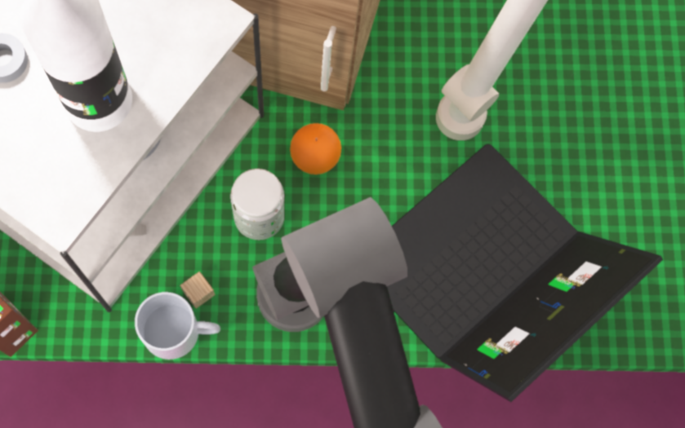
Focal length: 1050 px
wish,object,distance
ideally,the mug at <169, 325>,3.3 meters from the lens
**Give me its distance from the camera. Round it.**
Looks like 1.6 meters.

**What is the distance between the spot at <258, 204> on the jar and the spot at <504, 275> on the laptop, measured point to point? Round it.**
Around 0.4 meters.

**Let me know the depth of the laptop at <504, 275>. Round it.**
The laptop at <504, 275> sits about 1.7 meters away.

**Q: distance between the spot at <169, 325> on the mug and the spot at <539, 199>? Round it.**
roughly 0.6 meters

